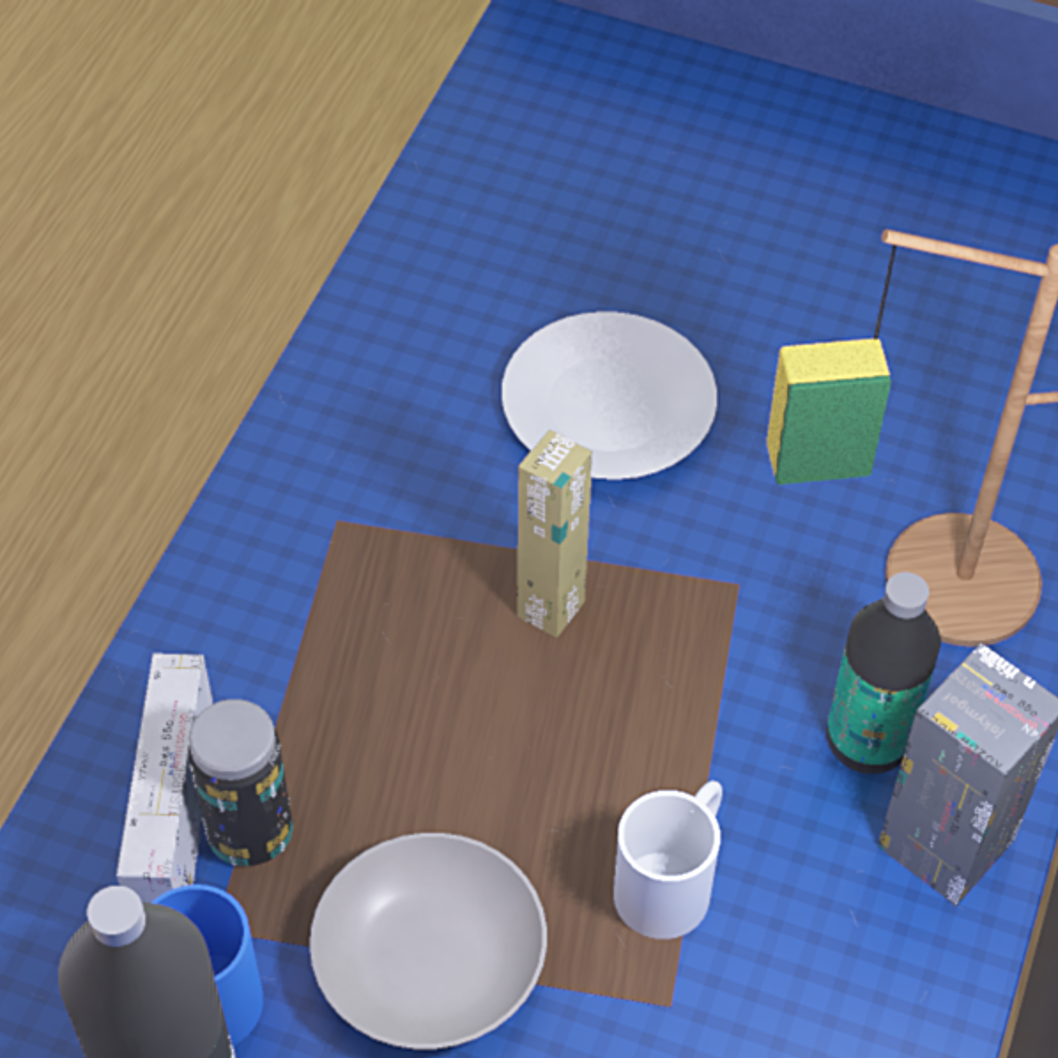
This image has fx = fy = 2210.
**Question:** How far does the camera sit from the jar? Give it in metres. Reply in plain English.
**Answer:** The jar sits about 1.51 m away.

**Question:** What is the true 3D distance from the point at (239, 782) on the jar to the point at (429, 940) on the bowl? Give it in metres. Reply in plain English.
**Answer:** My estimate is 0.19 m.

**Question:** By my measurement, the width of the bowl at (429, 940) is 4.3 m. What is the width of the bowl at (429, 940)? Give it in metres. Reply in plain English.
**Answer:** 4.3 m can't be right. It looks like about 0.16 m.

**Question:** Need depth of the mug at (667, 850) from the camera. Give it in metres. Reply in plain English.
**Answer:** Looks like 1.63 m.

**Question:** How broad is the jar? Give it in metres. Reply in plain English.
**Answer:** It measures about 0.06 m.

